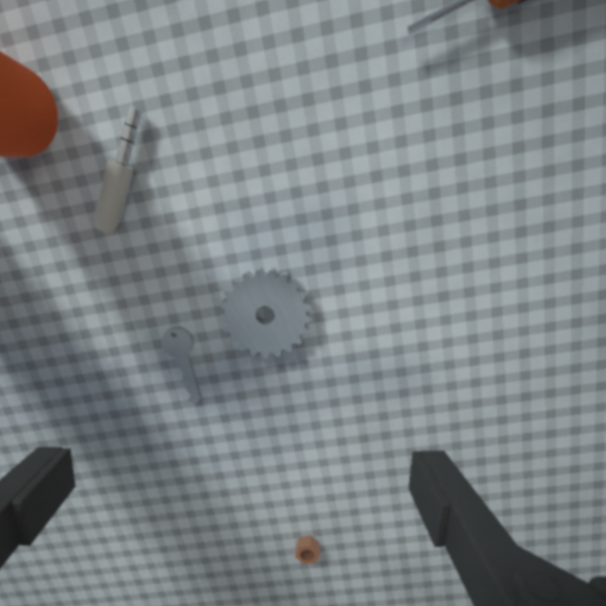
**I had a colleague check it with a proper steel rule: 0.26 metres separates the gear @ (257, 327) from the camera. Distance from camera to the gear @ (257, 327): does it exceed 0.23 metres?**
yes

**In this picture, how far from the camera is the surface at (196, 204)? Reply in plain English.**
0.248 metres.

